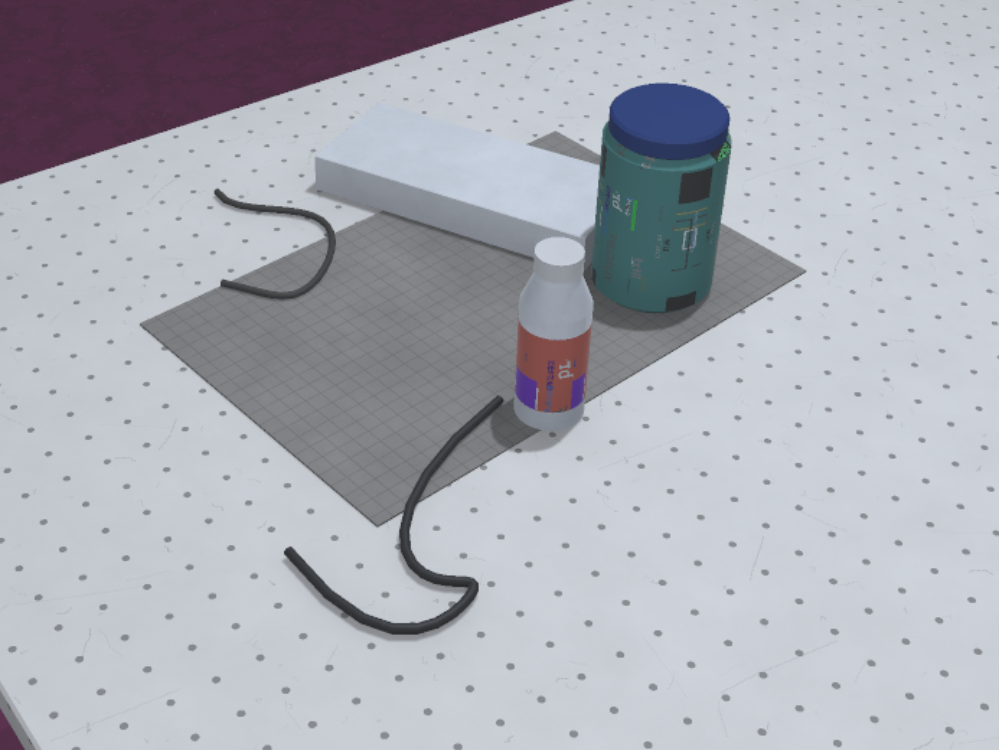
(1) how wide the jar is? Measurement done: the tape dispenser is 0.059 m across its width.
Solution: 0.082 m.
